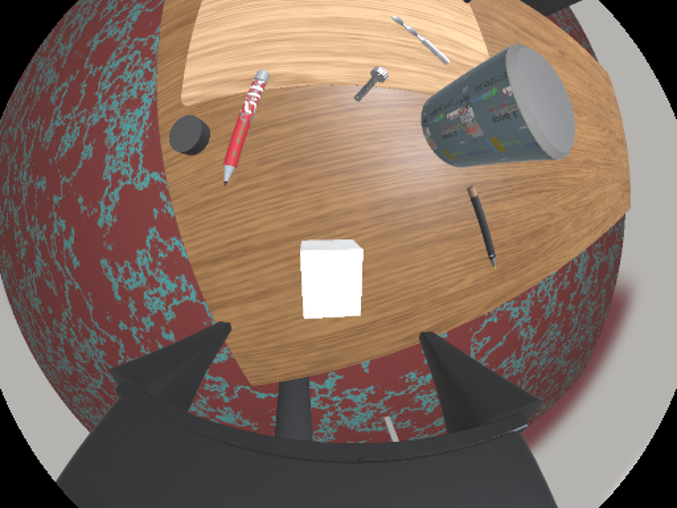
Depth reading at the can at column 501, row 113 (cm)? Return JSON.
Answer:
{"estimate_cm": 8.1}
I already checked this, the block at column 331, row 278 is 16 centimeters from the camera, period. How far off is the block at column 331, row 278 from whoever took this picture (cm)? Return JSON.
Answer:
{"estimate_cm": 16}
